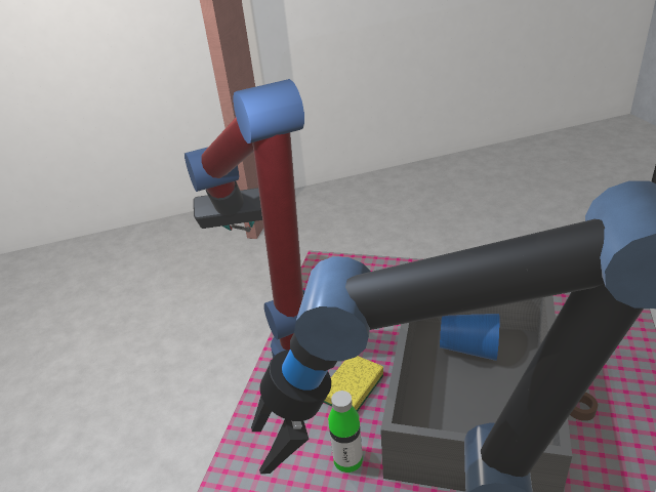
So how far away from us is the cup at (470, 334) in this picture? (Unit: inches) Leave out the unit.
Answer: 41
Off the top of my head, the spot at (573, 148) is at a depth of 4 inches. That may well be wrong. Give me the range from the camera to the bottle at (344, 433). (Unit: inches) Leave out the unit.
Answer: 34
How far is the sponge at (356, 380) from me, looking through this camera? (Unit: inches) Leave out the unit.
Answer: 41
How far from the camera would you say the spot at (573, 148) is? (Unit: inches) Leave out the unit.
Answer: 132
